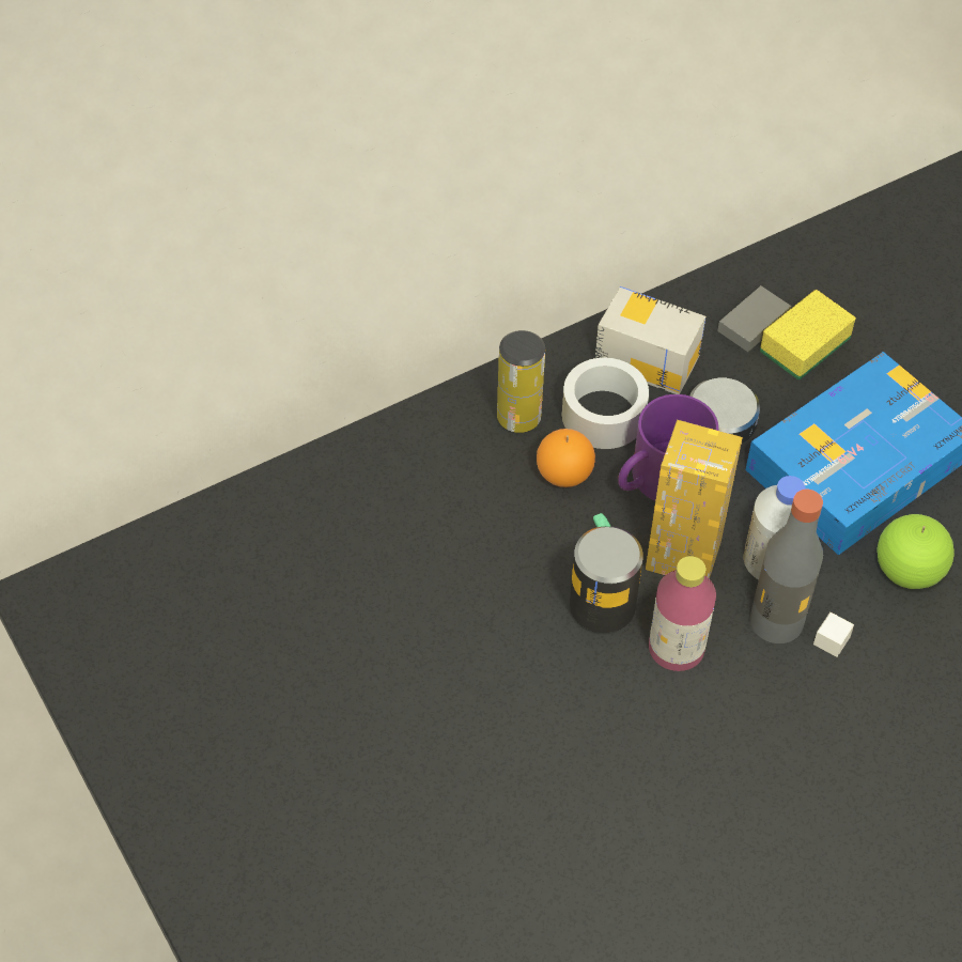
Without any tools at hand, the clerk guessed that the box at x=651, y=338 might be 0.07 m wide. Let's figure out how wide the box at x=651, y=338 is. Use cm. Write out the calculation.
Distance ≈ 232.1 cm
Endpoints: (638, 370), (663, 301)
Span in the image = √((663 - 638)² + (370 - 301)²) = 73 px
Focal length ≈ 1930 px
Actual span = distance · span in the image / focal length = 232.1 · 73 / 1930 = 8.8 cm
